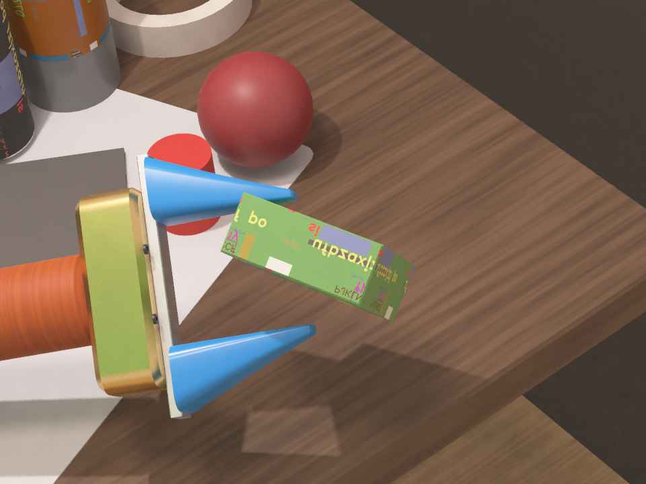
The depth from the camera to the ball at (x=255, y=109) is 113 cm.
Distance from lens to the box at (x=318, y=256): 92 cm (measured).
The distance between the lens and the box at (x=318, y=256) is 92 cm.
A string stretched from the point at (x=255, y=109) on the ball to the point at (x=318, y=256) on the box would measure 22 cm.
